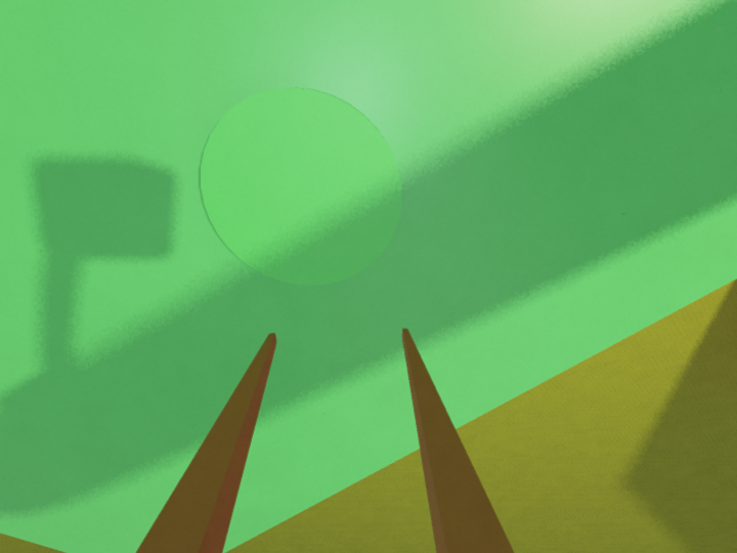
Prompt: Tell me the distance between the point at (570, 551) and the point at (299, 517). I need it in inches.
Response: 58.8 in

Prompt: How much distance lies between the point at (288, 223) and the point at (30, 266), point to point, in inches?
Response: 5.4 in

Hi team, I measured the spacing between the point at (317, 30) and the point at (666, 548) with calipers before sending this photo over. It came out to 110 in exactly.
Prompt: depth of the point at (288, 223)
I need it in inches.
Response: 6 in

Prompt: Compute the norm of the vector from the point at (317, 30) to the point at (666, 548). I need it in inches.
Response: 110 in

